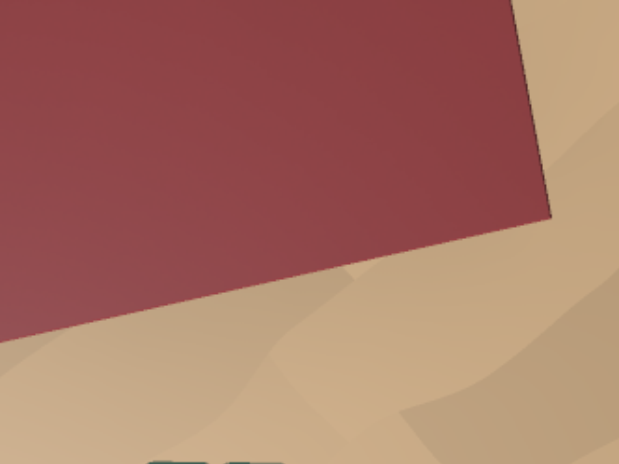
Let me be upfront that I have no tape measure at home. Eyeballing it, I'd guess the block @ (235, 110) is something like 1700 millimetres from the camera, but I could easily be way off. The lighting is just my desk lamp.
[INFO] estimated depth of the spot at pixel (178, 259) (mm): 150
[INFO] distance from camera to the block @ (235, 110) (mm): 147
